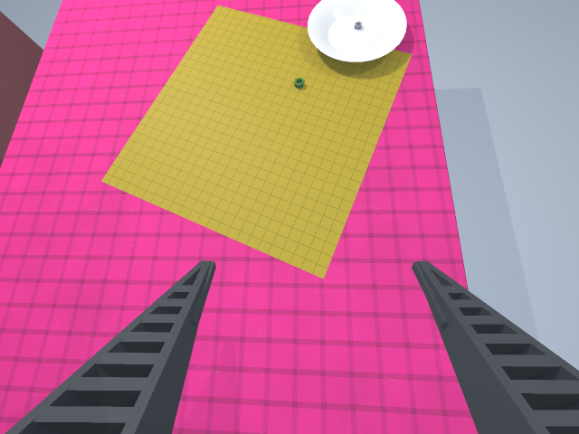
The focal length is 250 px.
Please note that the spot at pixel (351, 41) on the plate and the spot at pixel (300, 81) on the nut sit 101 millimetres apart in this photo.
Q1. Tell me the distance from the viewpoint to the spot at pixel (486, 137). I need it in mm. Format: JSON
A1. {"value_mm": 1249}

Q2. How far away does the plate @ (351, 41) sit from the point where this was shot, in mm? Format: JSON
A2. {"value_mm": 370}

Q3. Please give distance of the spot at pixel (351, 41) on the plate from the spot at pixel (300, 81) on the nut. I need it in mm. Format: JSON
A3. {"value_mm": 101}

